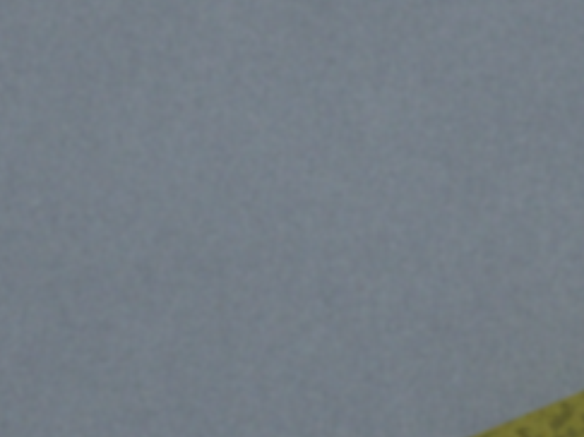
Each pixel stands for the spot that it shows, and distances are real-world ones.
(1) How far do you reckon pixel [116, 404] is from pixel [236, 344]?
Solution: 4.9 cm
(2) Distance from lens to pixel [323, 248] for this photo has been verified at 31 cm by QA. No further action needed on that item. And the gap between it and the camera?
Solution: 31 cm
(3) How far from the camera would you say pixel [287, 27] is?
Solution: 33.7 cm
